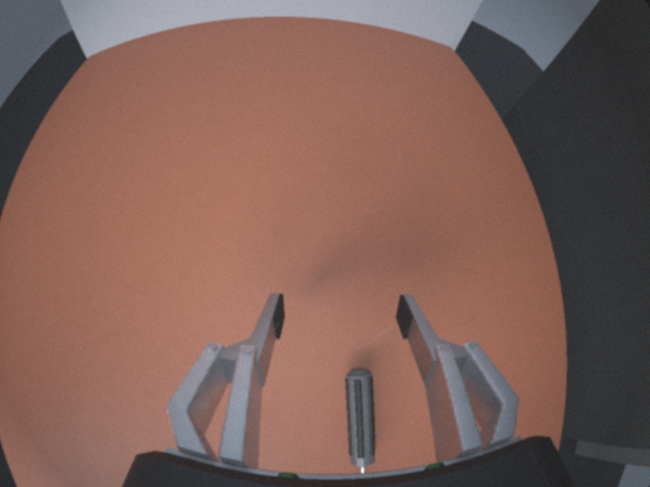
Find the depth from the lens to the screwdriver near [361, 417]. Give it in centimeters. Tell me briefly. Around 12 cm.
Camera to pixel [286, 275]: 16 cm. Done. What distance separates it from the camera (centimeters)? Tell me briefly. The stated value is 16 cm.
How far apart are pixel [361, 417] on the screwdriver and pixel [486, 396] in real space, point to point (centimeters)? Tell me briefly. Straight line: 7.9 cm.
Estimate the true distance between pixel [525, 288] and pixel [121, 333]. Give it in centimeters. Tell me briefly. I get 33.7 cm.
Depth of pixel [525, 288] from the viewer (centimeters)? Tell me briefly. 18.5 cm.
